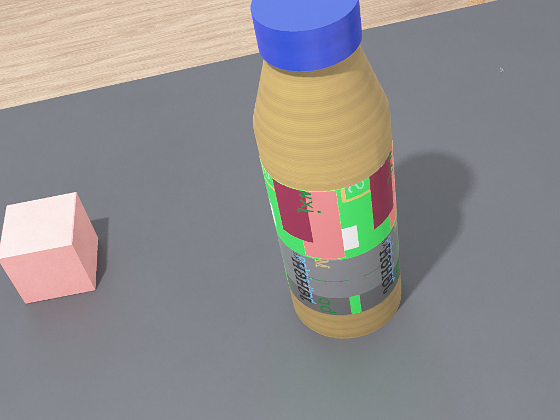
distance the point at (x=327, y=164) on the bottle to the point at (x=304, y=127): 14 mm
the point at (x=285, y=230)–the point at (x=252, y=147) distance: 122 mm
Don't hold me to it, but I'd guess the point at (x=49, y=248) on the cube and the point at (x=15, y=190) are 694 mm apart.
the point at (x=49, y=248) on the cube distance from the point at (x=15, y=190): 86 mm
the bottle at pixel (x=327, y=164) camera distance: 234 mm
